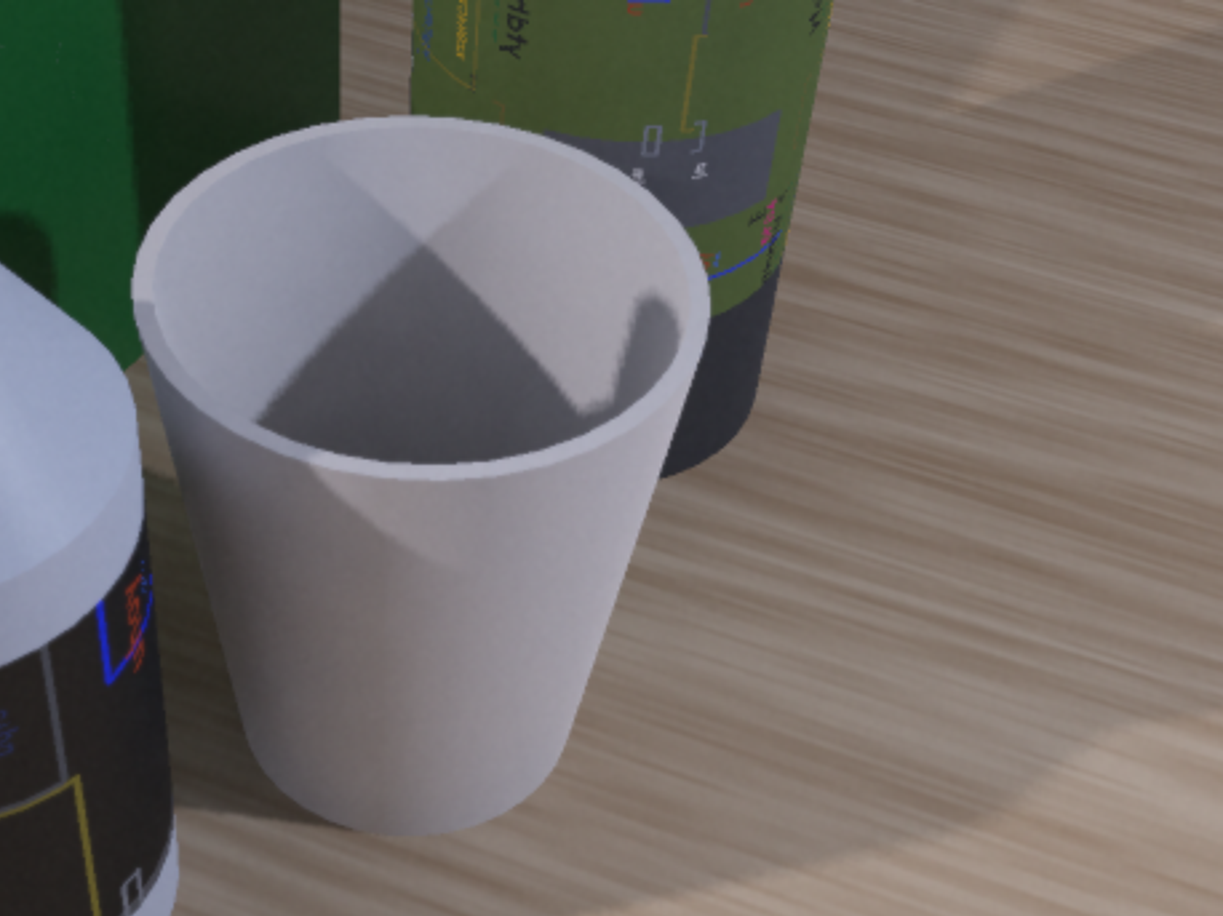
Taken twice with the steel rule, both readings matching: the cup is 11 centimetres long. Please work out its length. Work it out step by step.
Real size ≈ 11.0 cm (from the question)
So the length is 11.0 cm.
